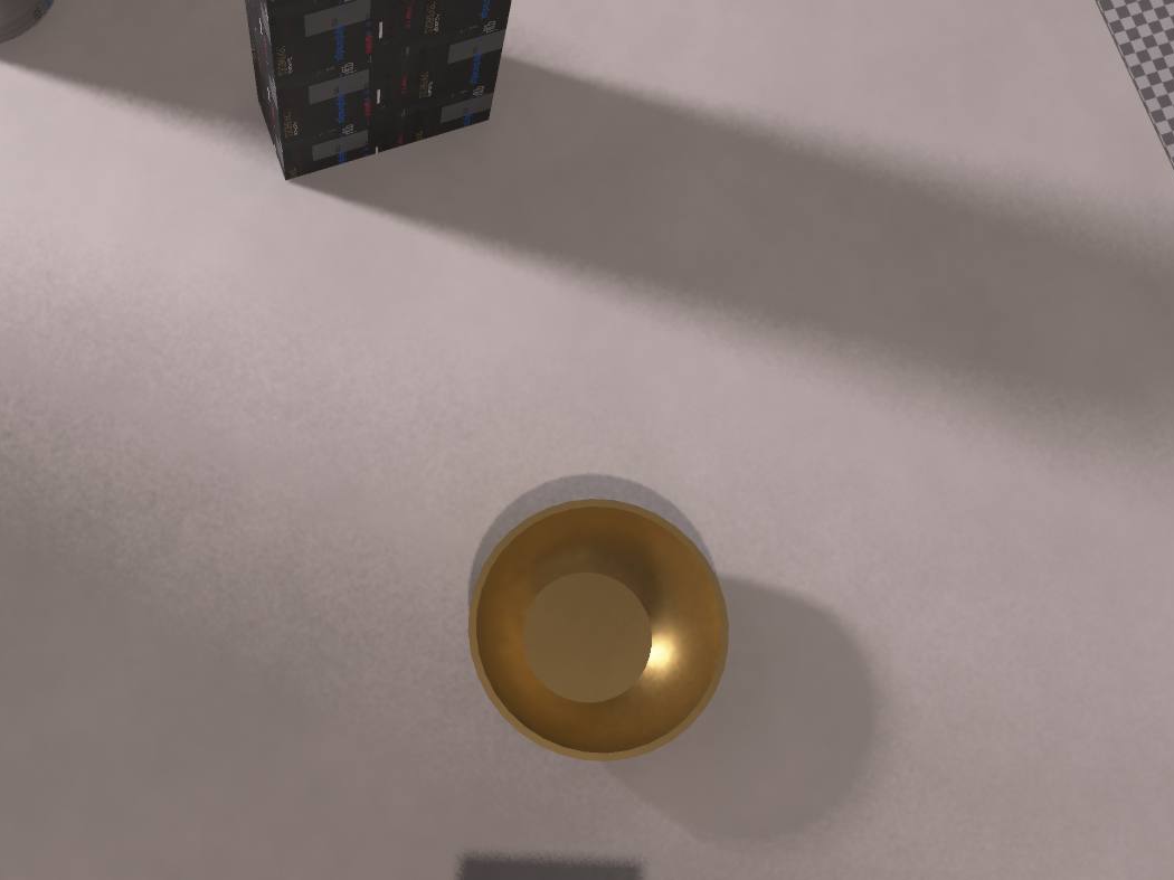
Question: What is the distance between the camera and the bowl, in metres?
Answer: About 0.657 m

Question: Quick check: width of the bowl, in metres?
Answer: About 0.098 m

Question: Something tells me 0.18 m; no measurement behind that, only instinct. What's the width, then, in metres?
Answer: About 0.098 m

